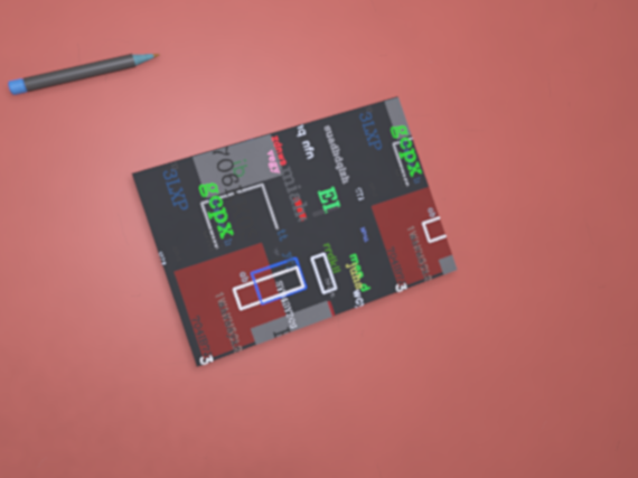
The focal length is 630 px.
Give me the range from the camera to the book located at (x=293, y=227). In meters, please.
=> 0.42m
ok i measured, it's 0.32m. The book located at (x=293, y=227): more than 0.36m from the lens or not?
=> No
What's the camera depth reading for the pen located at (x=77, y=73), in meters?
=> 0.3m
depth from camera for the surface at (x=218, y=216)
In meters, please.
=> 0.31m
